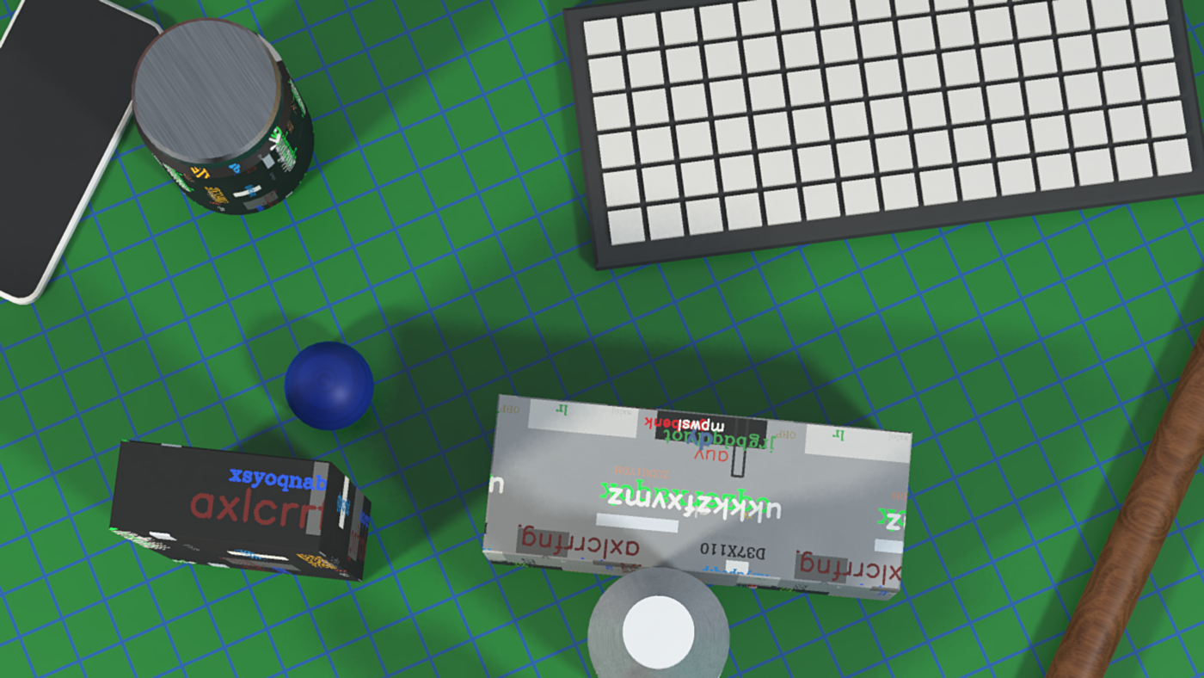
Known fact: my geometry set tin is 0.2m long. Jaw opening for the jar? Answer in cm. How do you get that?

Distance ~ 137.0 cm
Opposite edges: (153, 154), (292, 78)
Span in pixels = sqrt((292 - 153)**2 + (154 - 78)**2) = 158 px
Focal length ~ 2980 px
Physical span = distance * span in pixels / focal length = 137.0 * 158 / 2980 = 7.3 cm
